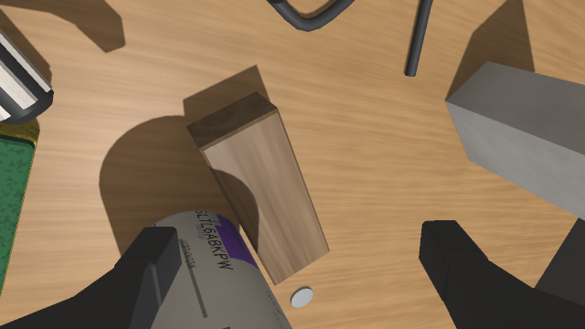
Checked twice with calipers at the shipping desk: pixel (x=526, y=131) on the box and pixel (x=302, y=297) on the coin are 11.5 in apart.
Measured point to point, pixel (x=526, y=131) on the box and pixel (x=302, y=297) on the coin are 11.5 in apart.
